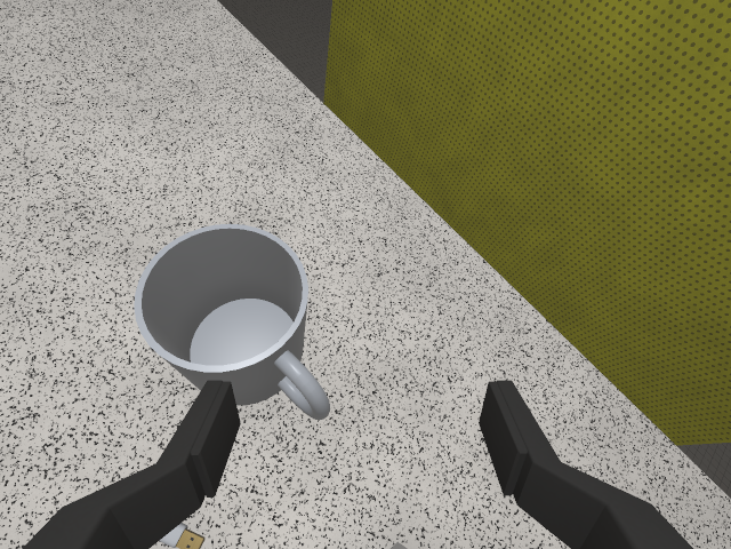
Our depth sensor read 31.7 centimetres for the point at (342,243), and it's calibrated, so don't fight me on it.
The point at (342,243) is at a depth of 31.7 centimetres.
